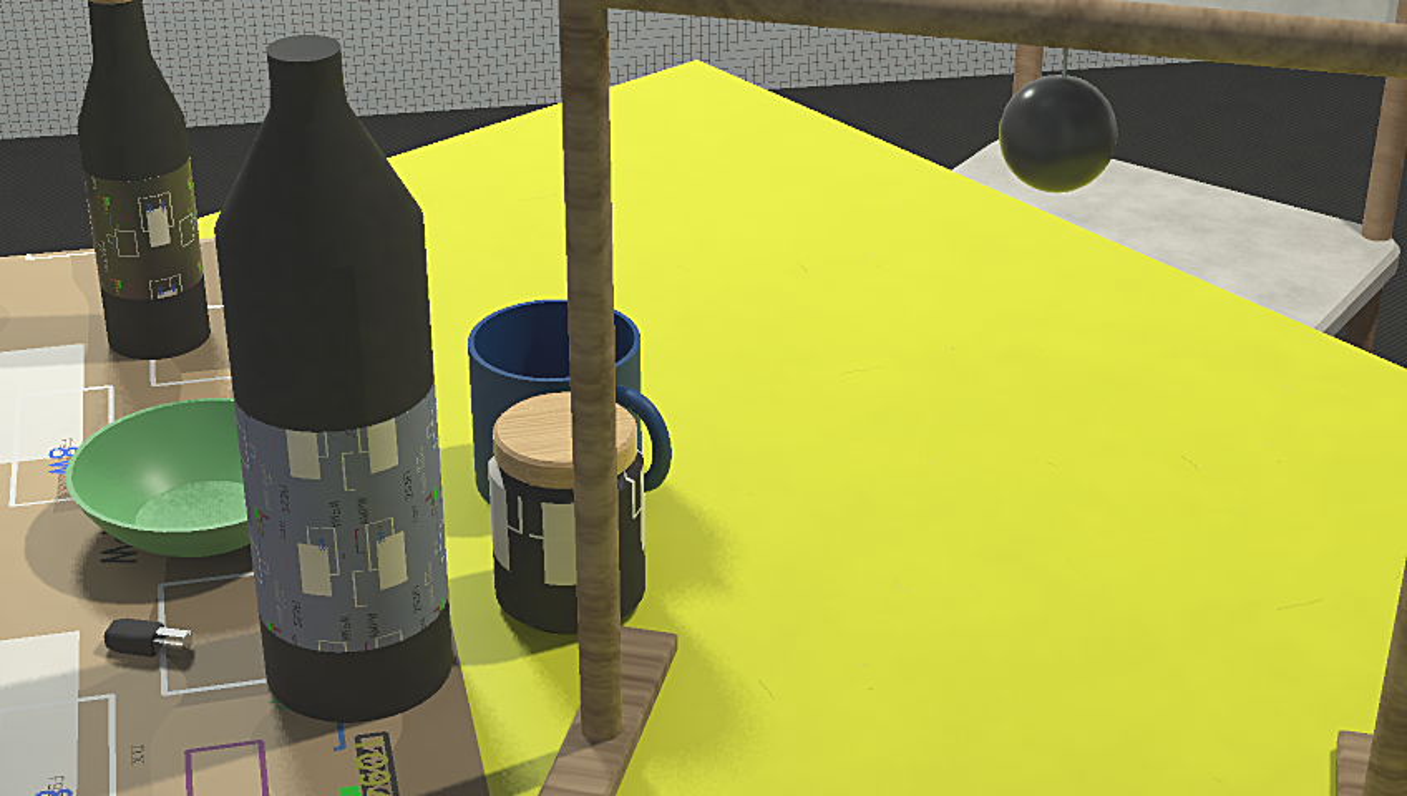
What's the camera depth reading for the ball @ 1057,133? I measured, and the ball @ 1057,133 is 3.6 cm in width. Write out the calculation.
Actual size ≈ 3.6 cm (from the question)
Edges: (999, 133), (1115, 133)
Apparent size = 1115 − 999 = 116 px
Focal length ≈ 2290 px
Depth = focal length × actual size / apparent size = 2290 × 3.6 / 116 = 71.1 cm
